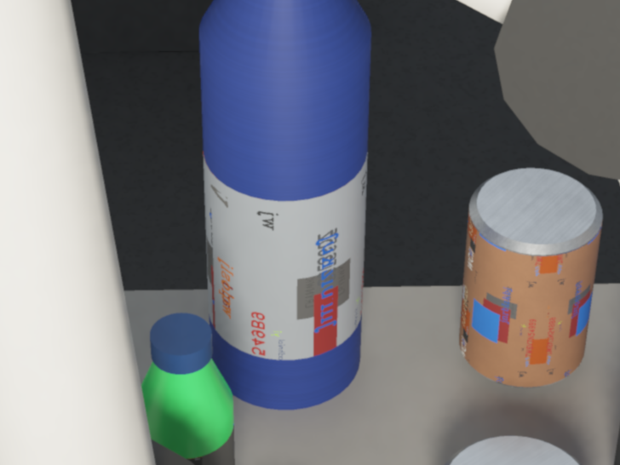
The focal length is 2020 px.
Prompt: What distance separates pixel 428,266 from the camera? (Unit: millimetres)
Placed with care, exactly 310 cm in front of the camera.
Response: That's 3100 millimetres.

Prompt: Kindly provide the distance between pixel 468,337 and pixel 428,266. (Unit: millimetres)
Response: 1600 millimetres

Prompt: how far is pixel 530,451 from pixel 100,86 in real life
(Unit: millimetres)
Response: It comes to 2151 millimetres.

